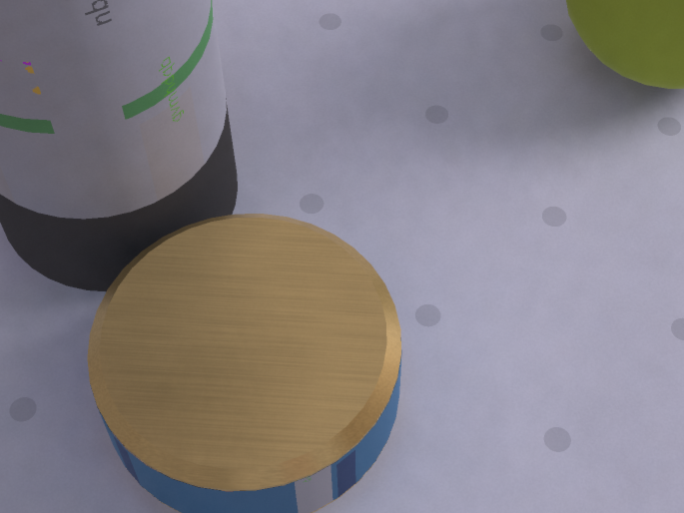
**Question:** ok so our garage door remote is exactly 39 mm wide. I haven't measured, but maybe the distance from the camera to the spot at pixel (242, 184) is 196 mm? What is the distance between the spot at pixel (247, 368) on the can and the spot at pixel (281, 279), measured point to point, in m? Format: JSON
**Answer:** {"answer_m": 0.029}

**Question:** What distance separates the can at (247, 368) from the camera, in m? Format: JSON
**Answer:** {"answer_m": 0.34}

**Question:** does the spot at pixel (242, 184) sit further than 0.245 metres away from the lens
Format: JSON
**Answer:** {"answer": true}

